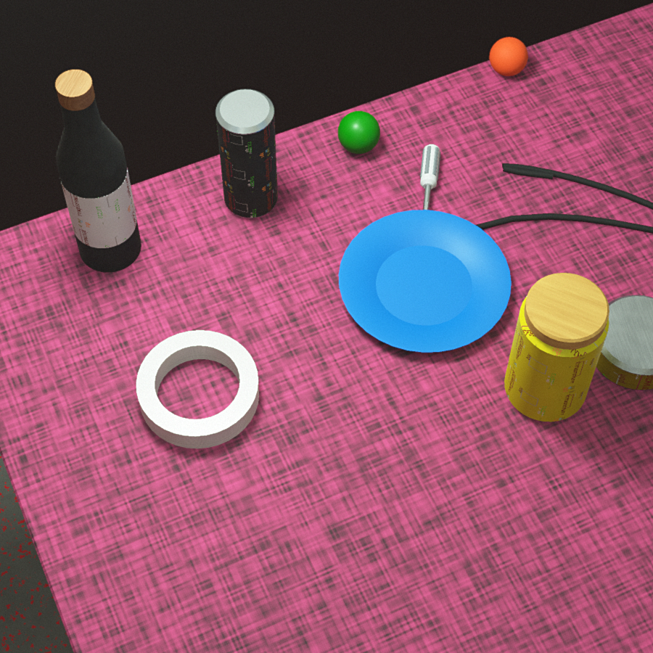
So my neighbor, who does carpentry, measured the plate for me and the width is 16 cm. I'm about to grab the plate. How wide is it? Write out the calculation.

True span ~ 16.0 cm (given)
Answer: 16.0 cm
